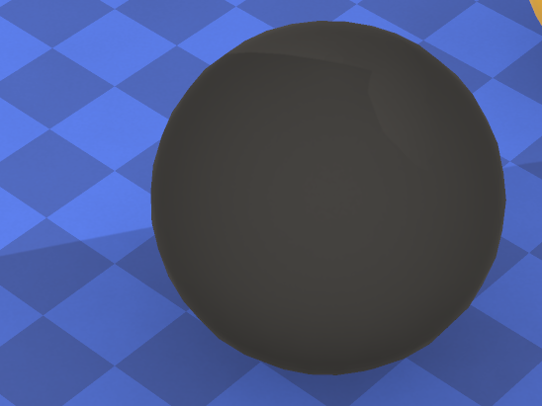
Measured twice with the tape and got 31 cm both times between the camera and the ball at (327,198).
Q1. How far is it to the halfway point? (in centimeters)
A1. 15.5 cm

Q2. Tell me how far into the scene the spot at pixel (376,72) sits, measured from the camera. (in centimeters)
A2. 31.8 cm

